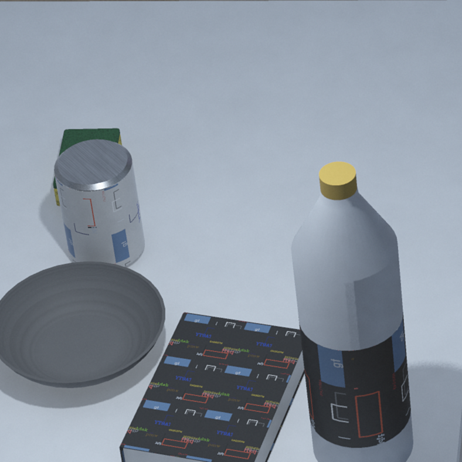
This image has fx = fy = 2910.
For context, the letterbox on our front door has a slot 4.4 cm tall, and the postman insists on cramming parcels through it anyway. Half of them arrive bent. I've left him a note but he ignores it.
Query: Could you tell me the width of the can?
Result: It measures about 7 cm.
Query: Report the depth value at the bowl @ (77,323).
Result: It's about 271 cm away.
